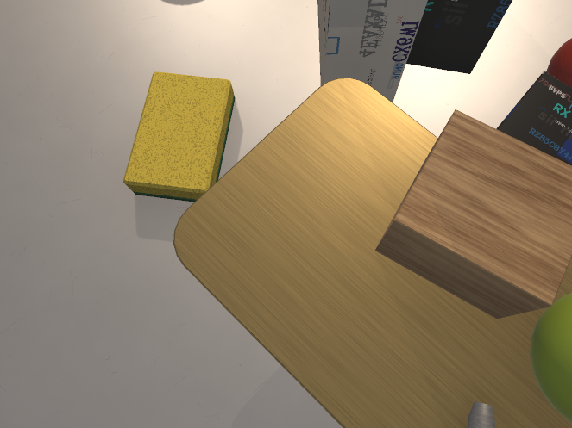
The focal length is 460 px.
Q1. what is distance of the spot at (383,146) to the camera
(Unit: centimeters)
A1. approx. 27.1 cm

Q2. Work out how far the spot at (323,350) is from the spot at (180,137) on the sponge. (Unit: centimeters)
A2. approx. 18.8 cm

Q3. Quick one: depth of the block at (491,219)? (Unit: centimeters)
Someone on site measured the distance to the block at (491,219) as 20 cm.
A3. 20 cm

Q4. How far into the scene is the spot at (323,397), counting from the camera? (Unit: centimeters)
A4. approx. 23.5 cm

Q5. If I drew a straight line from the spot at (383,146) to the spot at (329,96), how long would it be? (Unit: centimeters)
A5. approx. 4.8 cm

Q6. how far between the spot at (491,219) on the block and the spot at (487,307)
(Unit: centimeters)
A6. approx. 6 cm

